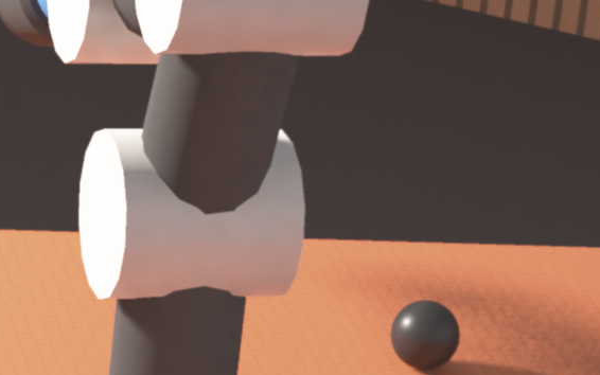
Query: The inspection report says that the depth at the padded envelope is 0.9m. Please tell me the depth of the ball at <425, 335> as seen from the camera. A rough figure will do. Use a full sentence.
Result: In camera coordinates, the ball at <425, 335> has a depth of 2.4m.
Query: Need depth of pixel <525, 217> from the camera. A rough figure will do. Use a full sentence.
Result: Pixel <525, 217> sits 5.1m from the camera.
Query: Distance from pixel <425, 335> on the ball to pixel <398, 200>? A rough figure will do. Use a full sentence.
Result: The segment joining pixel <425, 335> on the ball and pixel <398, 200> has a length of 2.7m.
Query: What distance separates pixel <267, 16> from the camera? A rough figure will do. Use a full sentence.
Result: Along the camera's viewing axis, pixel <267, 16> is 2m out.
